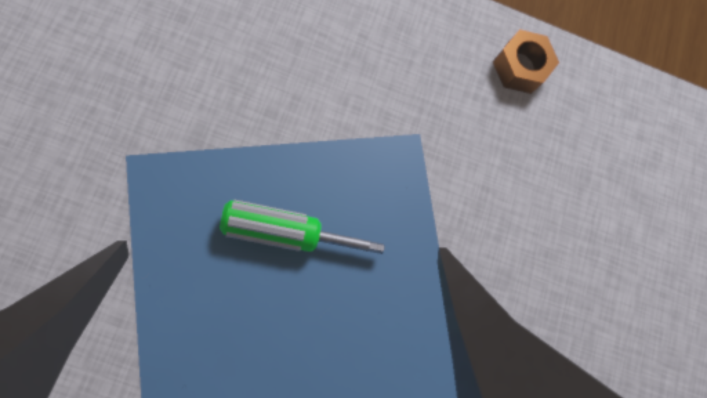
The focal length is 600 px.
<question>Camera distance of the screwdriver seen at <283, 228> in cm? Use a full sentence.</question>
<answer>The distance between the lens and the screwdriver seen at <283, 228> is 37.3cm.</answer>
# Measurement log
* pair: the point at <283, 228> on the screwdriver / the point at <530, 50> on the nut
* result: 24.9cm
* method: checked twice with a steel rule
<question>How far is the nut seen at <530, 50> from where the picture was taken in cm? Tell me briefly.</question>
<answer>The nut seen at <530, 50> sits 48.2cm from the camera.</answer>
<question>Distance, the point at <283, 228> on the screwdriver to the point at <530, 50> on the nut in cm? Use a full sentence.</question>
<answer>Taking depth into account, the point at <283, 228> on the screwdriver and the point at <530, 50> on the nut are 24.9cm apart.</answer>
